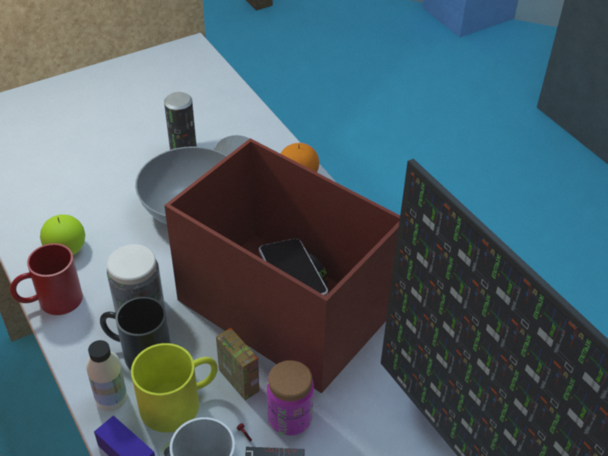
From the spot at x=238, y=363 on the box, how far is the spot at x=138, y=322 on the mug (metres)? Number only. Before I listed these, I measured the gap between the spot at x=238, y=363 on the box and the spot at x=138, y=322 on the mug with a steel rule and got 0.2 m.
0.2
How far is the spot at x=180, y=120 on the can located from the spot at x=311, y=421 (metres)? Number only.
0.64
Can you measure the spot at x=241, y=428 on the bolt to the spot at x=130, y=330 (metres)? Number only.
0.24
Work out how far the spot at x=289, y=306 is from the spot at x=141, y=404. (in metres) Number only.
0.26
